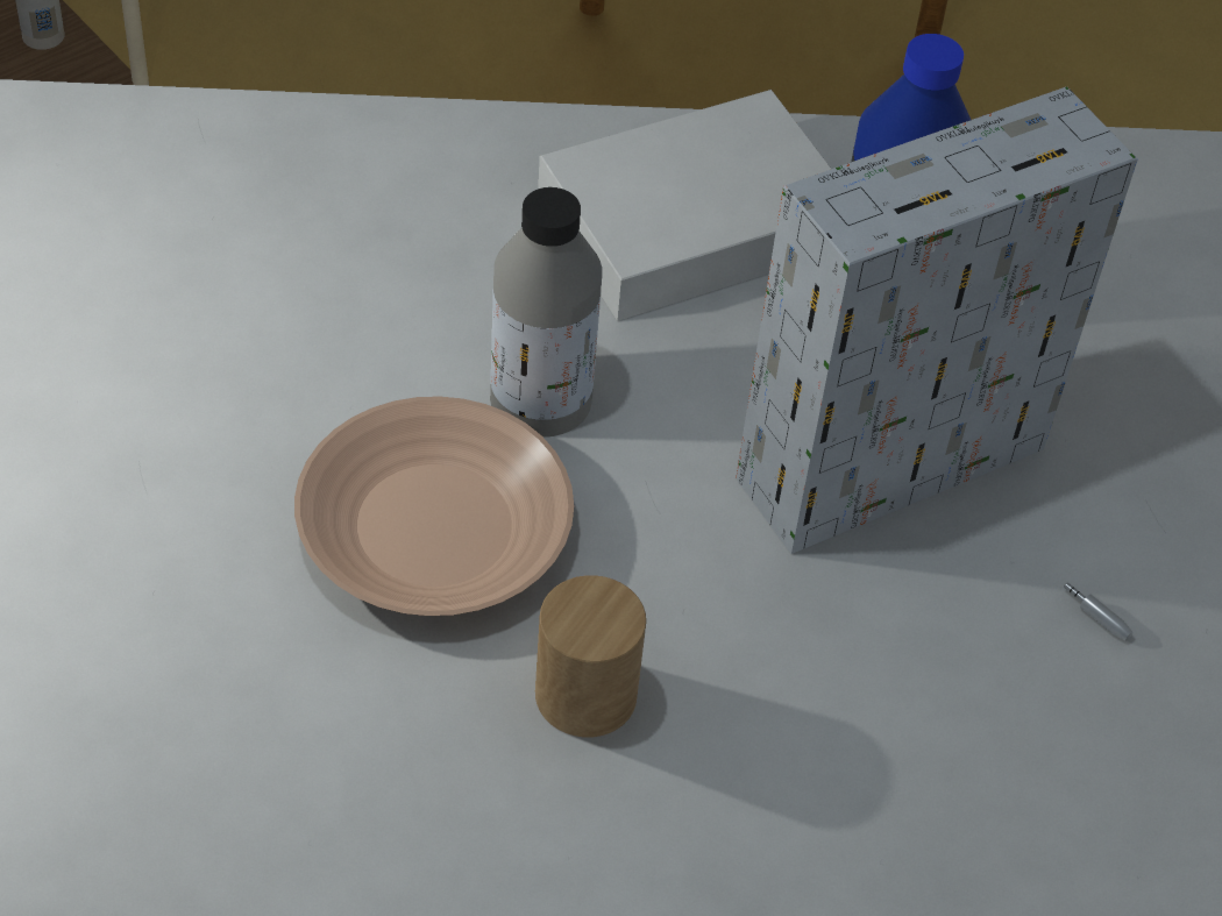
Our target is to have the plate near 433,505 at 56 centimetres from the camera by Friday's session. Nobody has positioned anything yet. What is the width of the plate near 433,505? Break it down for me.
Depth ~ 119.9 cm
Opposite edges: (295, 506), (573, 506)
Size in the image = 573 - 295 = 278 px
Focal length ~ 2280 px
True size = depth * size in the image / focal length = 119.9 * 278 / 2280 = 14.6 cm
